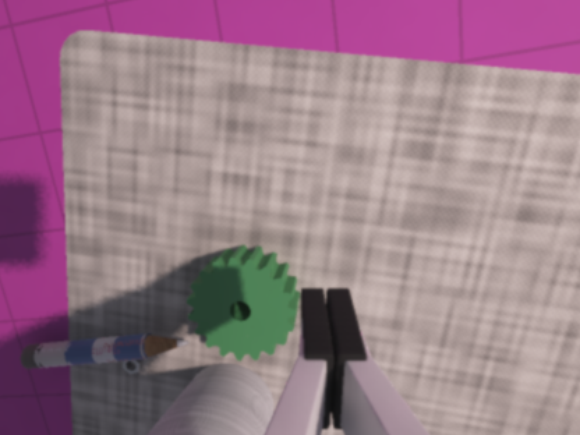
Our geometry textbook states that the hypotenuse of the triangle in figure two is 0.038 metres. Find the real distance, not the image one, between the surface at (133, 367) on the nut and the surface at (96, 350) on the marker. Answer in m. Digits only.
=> 0.024
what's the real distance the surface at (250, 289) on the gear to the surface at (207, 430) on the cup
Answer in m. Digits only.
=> 0.06
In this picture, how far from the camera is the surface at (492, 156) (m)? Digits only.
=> 0.171
